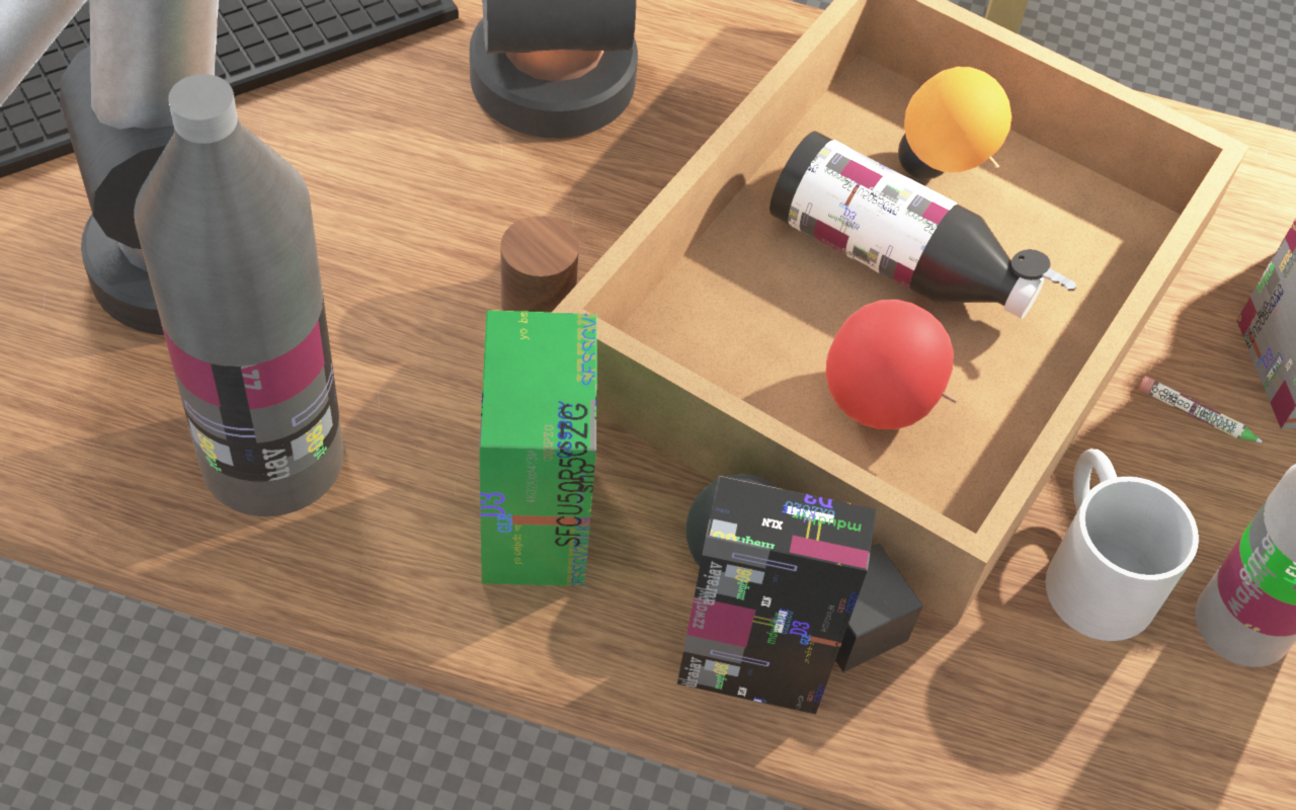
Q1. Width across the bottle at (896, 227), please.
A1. About 0.064 m.

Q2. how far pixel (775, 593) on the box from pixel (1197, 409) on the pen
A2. About 0.389 m.

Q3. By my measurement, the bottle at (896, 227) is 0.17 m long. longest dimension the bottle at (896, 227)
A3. 0.17 m.

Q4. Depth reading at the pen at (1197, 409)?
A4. About 1.028 m.

